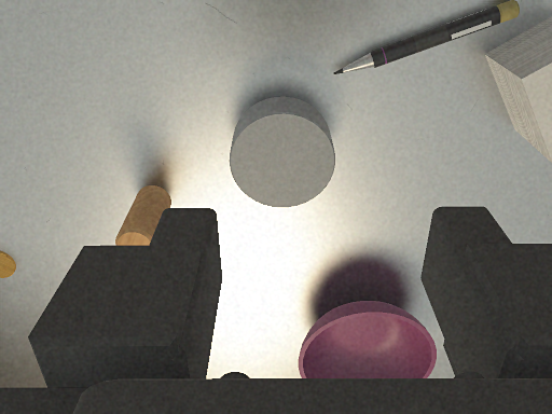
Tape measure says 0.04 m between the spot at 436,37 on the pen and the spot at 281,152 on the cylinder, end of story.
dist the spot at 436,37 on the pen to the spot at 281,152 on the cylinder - 0.04 m.
